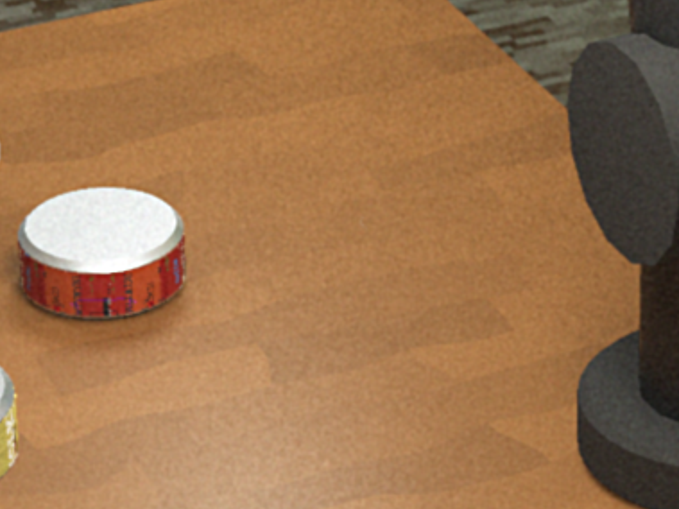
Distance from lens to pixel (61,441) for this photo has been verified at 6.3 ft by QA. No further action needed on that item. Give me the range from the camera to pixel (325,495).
6.2 ft
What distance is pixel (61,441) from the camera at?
6.3 ft
